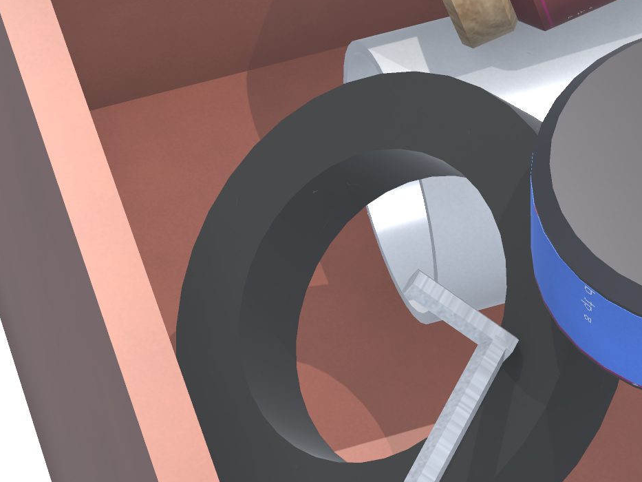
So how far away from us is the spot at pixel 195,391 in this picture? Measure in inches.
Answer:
around 28.5 inches
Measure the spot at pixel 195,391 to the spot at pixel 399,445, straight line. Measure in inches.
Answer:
around 3.7 inches
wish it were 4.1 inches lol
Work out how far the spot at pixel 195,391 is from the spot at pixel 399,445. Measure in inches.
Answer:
around 3.7 inches
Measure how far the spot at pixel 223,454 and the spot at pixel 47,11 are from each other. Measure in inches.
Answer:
around 5.8 inches
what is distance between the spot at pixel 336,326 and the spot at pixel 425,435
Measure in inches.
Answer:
around 1.7 inches
